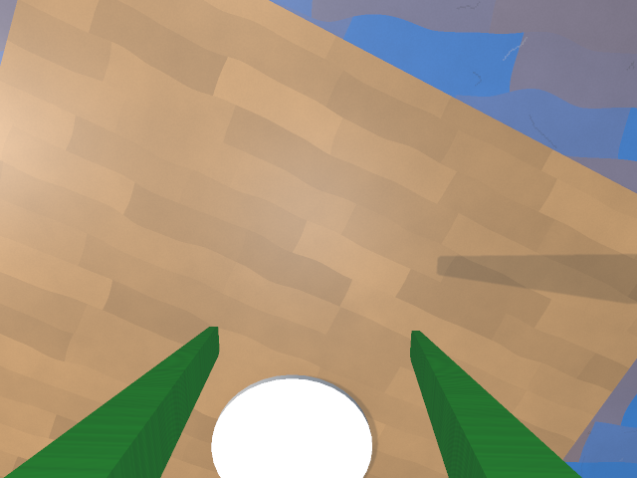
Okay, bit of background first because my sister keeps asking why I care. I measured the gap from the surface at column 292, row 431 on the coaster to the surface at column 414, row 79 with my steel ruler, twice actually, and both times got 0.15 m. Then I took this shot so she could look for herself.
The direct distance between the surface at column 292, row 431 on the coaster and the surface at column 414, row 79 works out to 0.15 m.
